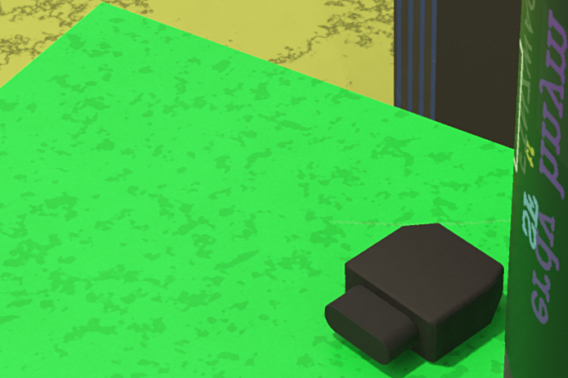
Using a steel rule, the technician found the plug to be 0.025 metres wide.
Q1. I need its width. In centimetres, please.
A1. 2.5

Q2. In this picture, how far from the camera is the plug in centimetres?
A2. 36.6

